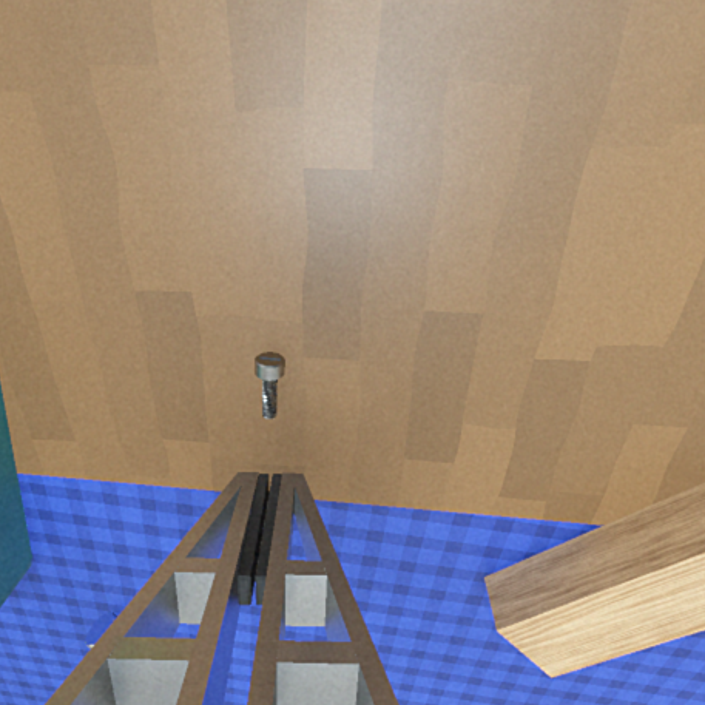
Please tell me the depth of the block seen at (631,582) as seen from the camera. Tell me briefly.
Somewhere near 188 mm.
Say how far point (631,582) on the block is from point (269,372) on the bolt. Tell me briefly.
~163 mm
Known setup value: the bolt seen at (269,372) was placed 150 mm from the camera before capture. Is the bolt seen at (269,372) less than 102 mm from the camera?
nope
